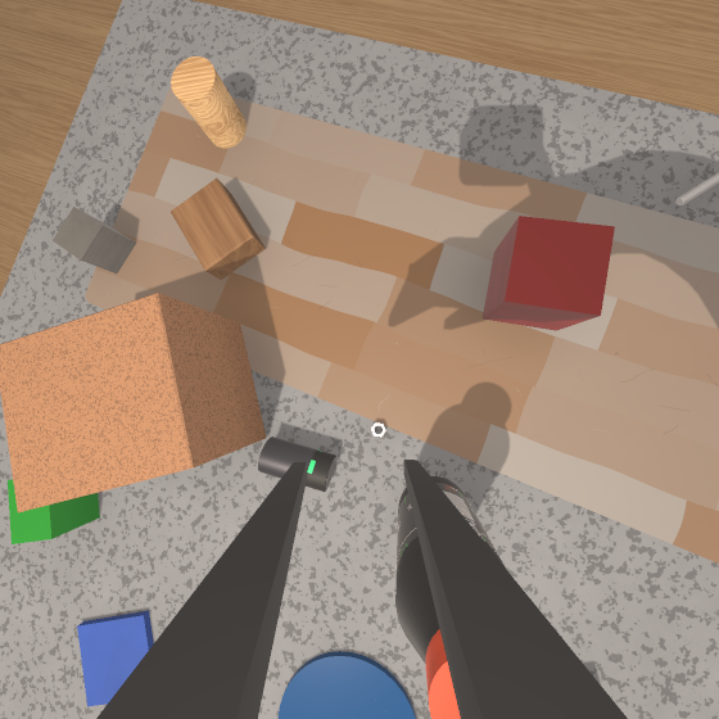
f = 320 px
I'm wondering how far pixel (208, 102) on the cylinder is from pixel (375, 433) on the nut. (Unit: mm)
Approximately 267 mm.
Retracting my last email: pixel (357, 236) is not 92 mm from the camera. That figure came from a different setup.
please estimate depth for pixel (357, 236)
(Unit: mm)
Approximately 249 mm.
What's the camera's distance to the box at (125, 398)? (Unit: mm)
Approximately 167 mm.
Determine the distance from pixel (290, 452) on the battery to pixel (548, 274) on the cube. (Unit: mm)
Approximately 197 mm.
